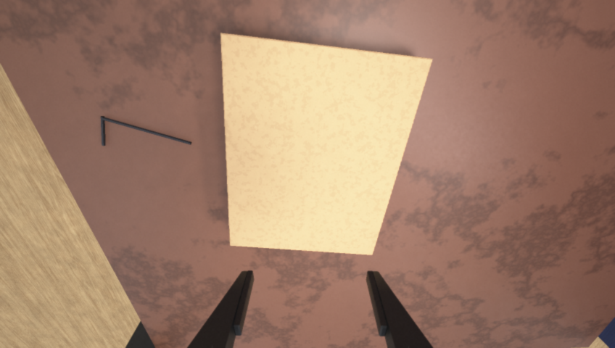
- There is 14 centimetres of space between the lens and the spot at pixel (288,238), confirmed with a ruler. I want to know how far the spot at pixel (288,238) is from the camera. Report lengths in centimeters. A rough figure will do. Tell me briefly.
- The spot at pixel (288,238) is at a depth of 14 centimetres.
